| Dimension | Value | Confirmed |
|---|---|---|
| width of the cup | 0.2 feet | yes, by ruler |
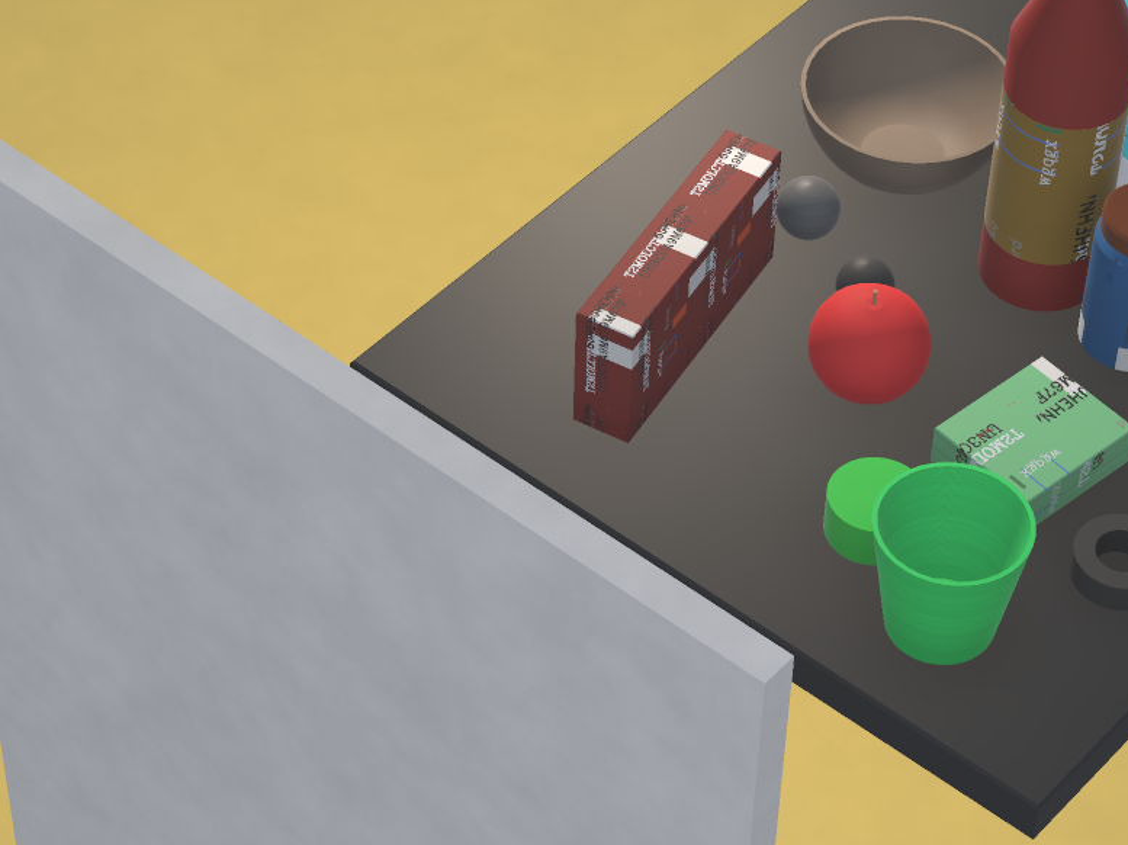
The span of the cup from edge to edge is 0.2 feet.
